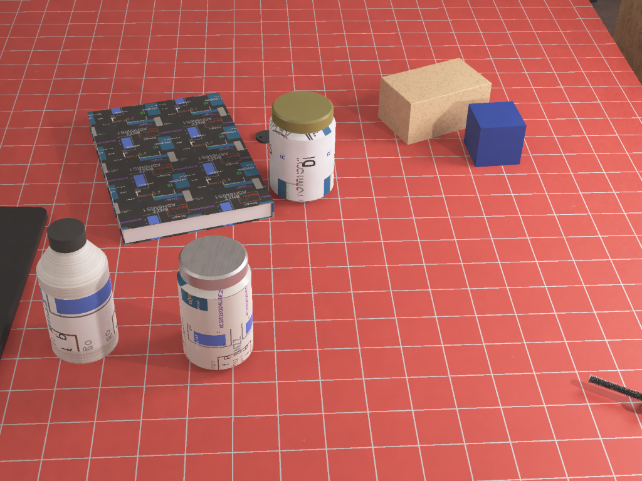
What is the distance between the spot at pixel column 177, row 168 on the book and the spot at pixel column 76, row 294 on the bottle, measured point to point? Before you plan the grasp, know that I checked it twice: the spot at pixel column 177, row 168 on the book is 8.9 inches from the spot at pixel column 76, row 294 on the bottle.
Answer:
8.9 inches
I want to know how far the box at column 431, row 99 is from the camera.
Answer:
35.9 inches
